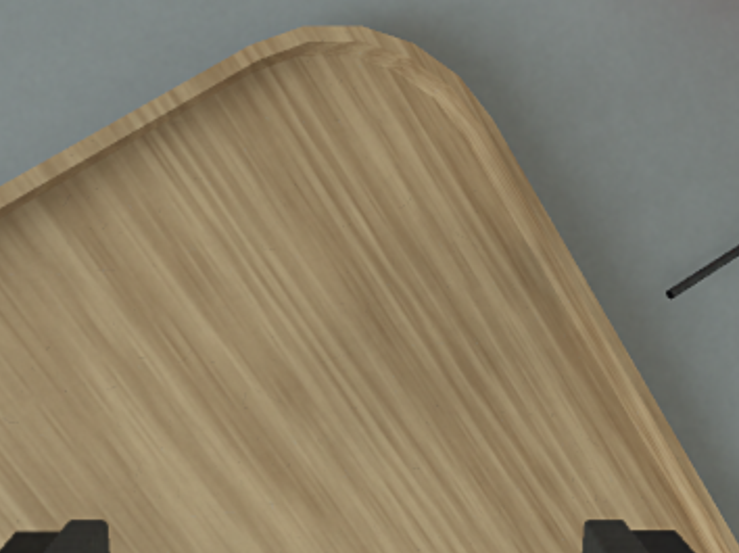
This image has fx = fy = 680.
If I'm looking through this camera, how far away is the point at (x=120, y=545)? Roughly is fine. The distance between the lens and the point at (x=120, y=545) is 16 centimeters.
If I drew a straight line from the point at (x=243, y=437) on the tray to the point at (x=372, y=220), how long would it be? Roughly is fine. The Euclidean distance from the point at (x=243, y=437) on the tray to the point at (x=372, y=220) measures 7 centimeters.
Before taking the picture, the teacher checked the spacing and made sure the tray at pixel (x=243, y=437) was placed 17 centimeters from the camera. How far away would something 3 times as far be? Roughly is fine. That comes to 51 centimeters.
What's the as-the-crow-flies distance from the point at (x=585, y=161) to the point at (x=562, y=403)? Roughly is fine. From the point at (x=585, y=161) to the point at (x=562, y=403) it is 7 centimeters.
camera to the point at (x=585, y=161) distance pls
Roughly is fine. The camera is separated from the point at (x=585, y=161) by 21 centimeters.
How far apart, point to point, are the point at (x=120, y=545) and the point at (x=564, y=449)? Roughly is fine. Straight-line distance, the point at (x=120, y=545) to the point at (x=564, y=449): 13 centimeters.
